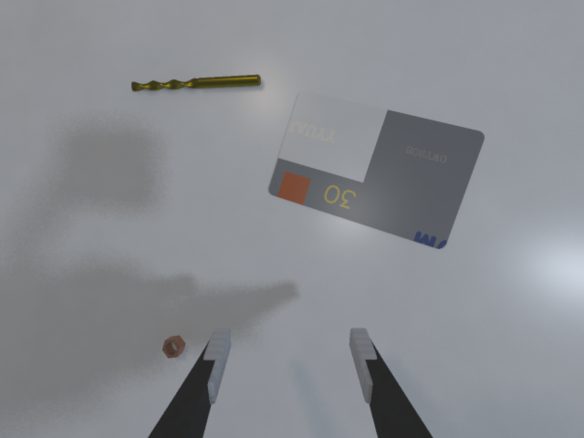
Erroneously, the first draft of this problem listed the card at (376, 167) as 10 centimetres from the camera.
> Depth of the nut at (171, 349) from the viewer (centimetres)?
14.5 cm
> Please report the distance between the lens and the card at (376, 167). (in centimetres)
12.4 cm
